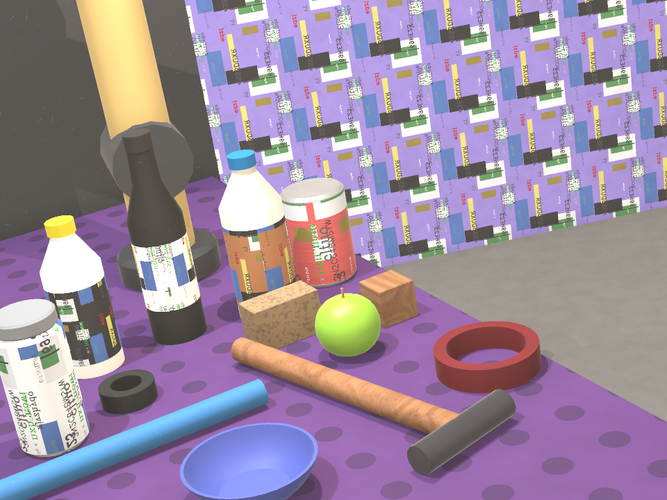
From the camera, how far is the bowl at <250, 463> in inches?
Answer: around 41.7 in
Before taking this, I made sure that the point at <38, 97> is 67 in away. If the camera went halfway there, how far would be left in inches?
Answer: 33.5 in
